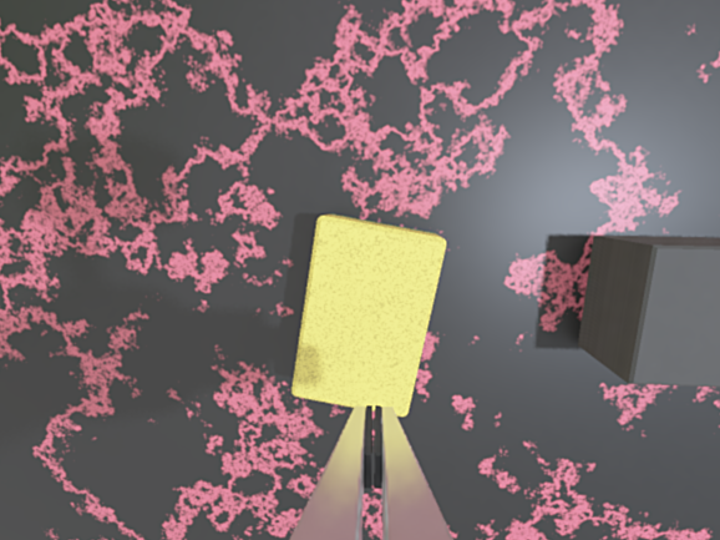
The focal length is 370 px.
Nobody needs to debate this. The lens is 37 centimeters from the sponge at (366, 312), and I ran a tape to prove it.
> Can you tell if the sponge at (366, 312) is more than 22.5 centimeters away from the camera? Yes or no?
Yes.
